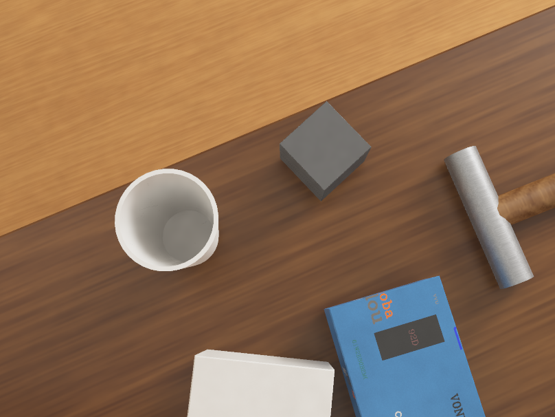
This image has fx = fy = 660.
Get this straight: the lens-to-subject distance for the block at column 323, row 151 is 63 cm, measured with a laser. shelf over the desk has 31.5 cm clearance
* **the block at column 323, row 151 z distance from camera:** 63 cm
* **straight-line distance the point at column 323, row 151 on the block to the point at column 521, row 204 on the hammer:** 20.4 cm
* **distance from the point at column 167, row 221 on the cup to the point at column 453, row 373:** 31.4 cm
